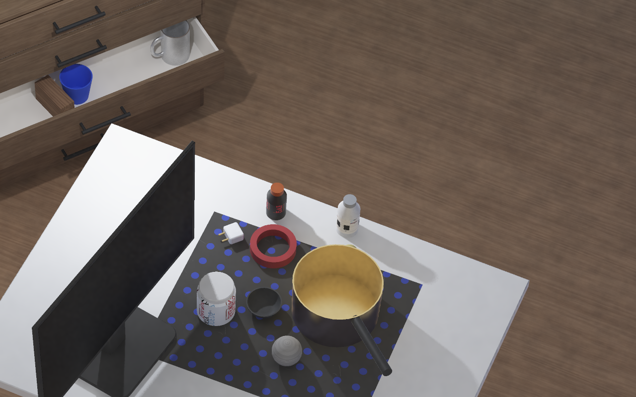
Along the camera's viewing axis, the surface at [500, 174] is 6.54 metres out.
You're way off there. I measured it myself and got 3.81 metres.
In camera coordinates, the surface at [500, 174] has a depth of 3.81 metres.
